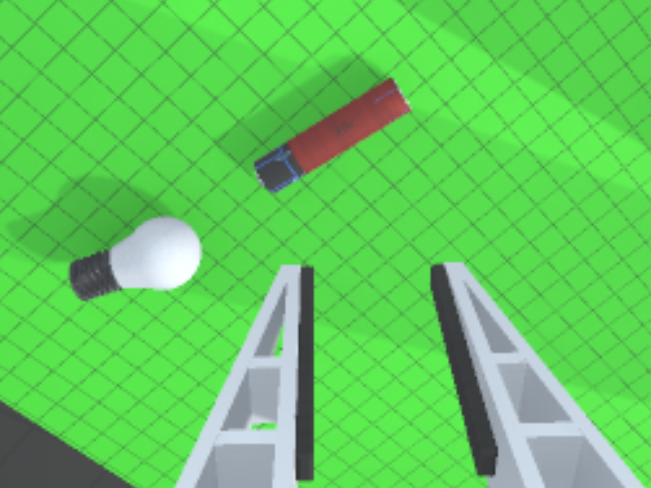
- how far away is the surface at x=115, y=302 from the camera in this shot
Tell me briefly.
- 217 mm or so.
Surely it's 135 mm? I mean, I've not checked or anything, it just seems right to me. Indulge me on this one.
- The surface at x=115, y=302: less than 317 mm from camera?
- Yep.
